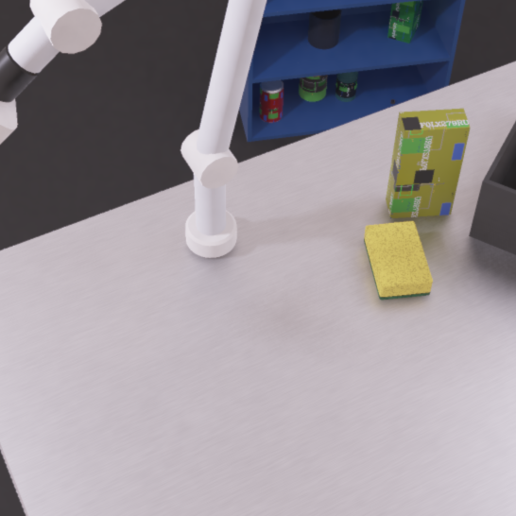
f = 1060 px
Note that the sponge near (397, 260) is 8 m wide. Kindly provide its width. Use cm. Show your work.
8 m can't be right, so I'll go by the picture.
Depth ~ 149.7 cm
Edges: (370, 267), (423, 253)
Apparent size = sqrt((423 - 370)**2 + (267 - 253)**2) = 55 px
Real size = depth * apparent size / focal length = 149.7 * 55 / 1060 = 7.8 cm
